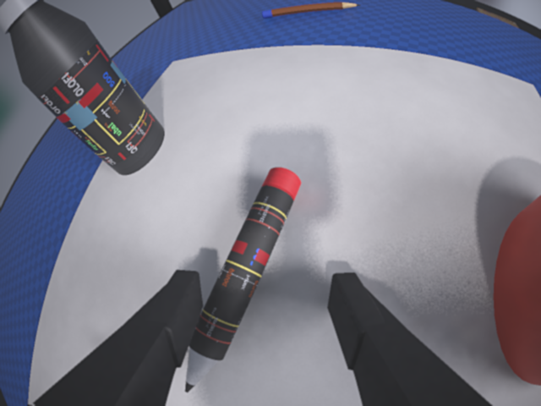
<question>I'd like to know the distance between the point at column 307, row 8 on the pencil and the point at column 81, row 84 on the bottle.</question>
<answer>24.4 centimeters</answer>
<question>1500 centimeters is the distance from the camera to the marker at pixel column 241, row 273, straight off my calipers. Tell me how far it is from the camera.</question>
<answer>That 1500 centimeters doesn't fit this picture. I'd estimate 9.4 centimeters.</answer>
